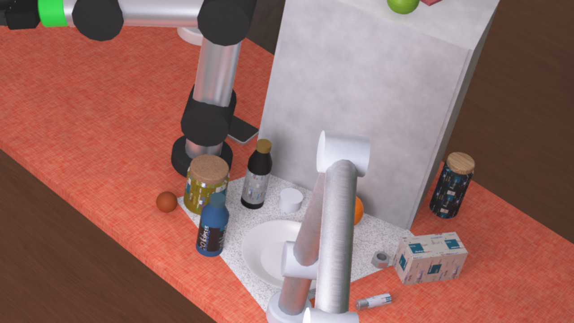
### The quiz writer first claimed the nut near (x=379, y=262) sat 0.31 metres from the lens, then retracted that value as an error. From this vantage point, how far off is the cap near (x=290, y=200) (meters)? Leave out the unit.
2.03

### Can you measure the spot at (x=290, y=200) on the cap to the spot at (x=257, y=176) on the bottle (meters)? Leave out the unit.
0.1

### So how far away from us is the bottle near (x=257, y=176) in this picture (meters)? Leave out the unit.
1.97

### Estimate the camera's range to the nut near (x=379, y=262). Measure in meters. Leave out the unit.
1.95

